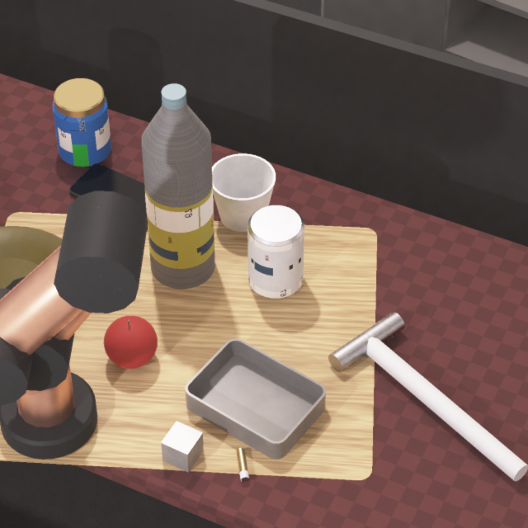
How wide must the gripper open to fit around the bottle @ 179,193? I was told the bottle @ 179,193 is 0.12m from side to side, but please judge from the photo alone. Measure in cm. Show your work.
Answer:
Depth ≈ 202.8 cm
Edges: (144, 187), (212, 184)
Size in the image = √((212 - 144)² + (187 - 184)²) = 68 px
Focal length ≈ 1590 px
Actual size = depth · size in the image / focal length = 202.8 · 68 / 1590 = 8.7 cm
